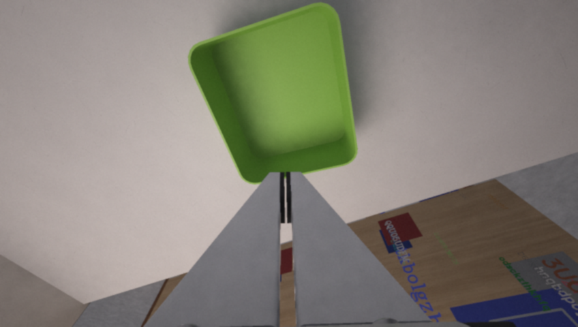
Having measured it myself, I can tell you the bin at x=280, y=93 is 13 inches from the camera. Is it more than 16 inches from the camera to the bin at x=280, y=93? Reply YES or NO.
NO
